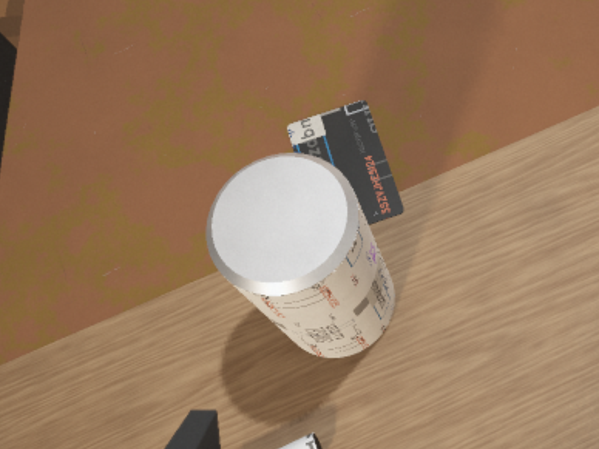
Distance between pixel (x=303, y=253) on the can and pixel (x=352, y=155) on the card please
17 centimetres
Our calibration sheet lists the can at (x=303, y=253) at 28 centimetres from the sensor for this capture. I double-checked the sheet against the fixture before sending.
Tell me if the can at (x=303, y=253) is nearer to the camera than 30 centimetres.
yep
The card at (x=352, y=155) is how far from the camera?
42 centimetres
